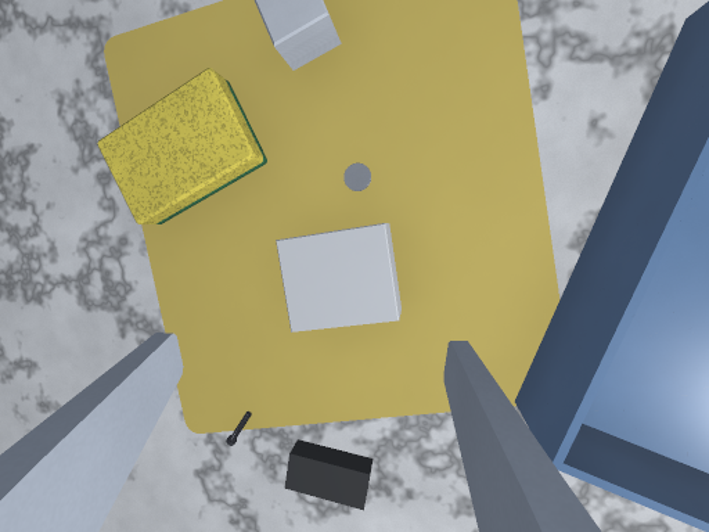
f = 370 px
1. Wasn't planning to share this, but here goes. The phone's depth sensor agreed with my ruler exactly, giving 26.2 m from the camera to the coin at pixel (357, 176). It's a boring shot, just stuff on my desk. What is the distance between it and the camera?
26.2 m can't be right. It looks like about 26.2cm.
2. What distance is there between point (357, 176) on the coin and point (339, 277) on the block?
7.6cm
